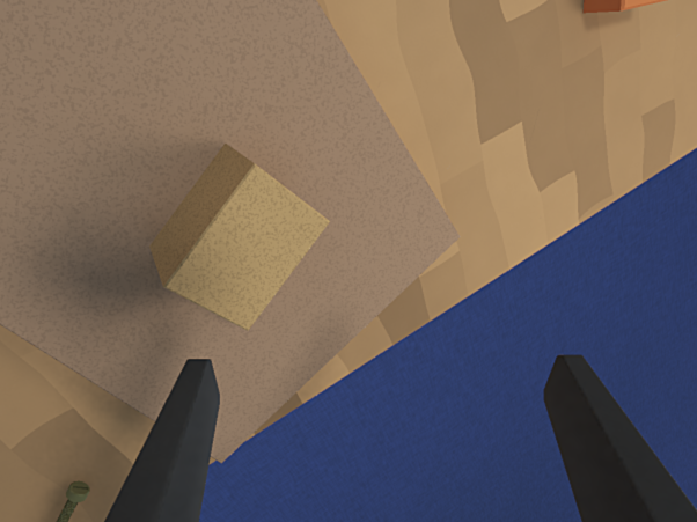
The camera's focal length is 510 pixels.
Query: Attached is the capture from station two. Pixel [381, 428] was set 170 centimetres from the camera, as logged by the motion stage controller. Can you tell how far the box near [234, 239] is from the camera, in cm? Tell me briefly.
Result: The z-distance from the camera to the box near [234, 239] is 20.3 centimetres.
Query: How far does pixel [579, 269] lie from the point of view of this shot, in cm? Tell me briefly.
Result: The z-distance from the camera to pixel [579, 269] is 185.3 centimetres.
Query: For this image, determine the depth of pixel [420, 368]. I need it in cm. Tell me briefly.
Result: Measured from the camera, pixel [420, 368] is 167.8 centimetres away.
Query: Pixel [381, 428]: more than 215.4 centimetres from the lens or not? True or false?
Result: False
